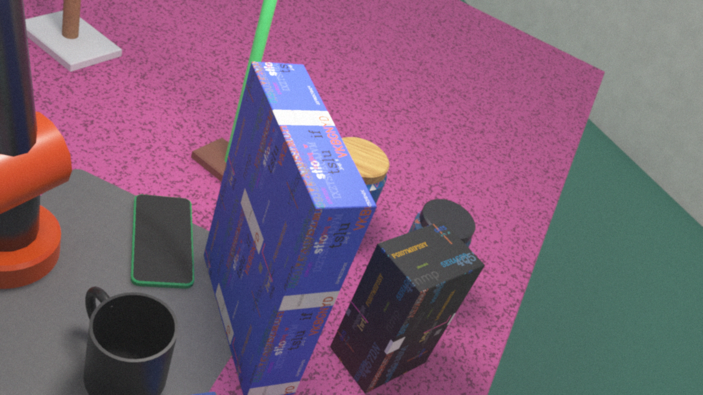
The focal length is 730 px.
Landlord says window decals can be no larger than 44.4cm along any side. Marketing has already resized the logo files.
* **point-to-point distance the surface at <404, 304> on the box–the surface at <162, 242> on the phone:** 30.9cm
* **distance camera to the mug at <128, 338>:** 73.3cm
